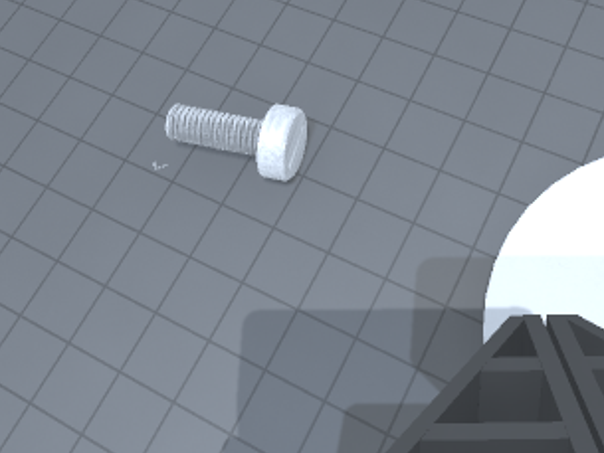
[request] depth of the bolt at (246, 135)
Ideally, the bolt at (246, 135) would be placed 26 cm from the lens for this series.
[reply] It's 19.6 cm away.
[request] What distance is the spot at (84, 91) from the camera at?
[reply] The spot at (84, 91) sits about 22.7 cm away.
